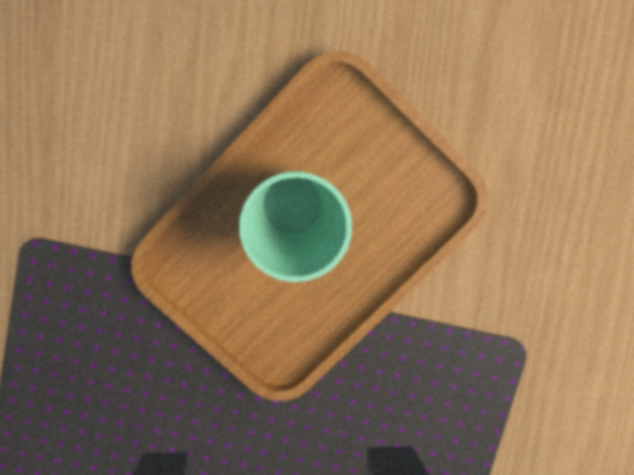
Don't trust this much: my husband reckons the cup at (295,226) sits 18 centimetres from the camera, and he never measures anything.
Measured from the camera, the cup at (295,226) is 51.2 centimetres away.
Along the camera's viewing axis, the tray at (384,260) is 52.5 centimetres out.
